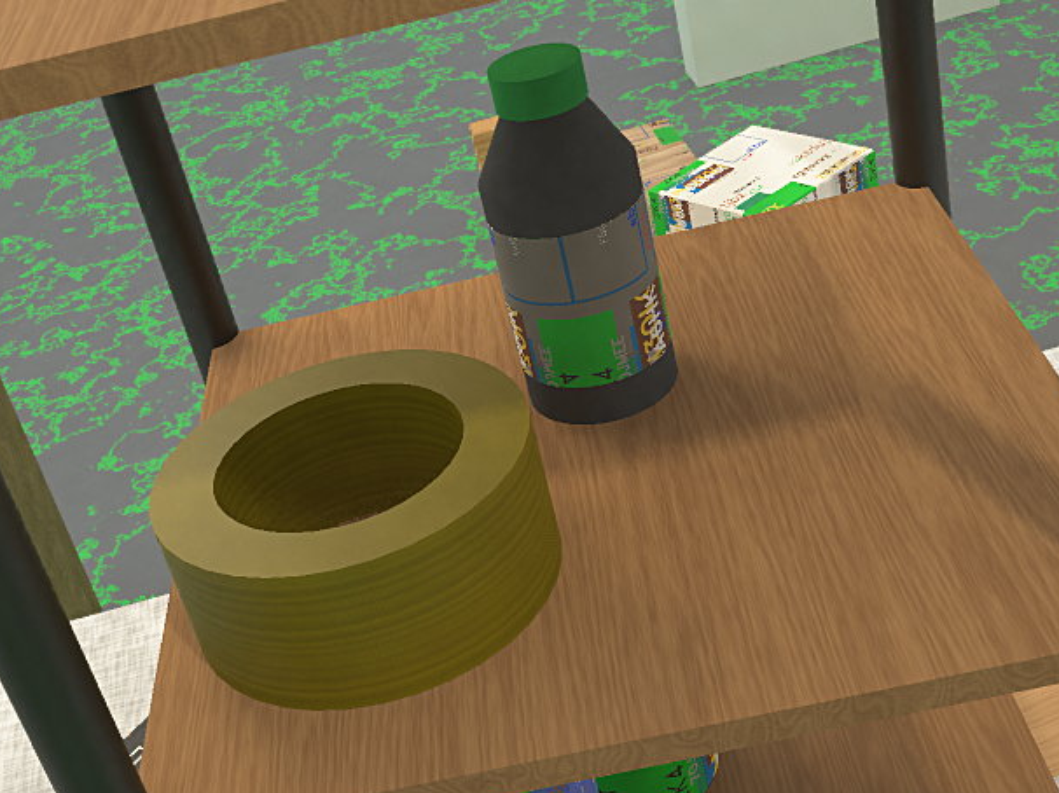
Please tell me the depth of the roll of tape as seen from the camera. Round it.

18 inches

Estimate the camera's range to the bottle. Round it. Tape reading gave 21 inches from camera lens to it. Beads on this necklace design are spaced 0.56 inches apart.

21 inches

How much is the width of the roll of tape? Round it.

4 inches

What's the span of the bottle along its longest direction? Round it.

5 inches

